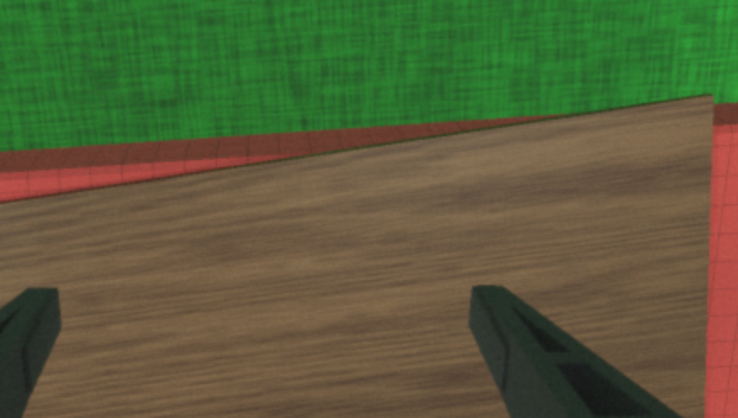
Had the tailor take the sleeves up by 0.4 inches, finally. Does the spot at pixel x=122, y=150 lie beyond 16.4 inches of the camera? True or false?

False.

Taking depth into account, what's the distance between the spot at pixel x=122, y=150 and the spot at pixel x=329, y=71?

About 25.8 inches.

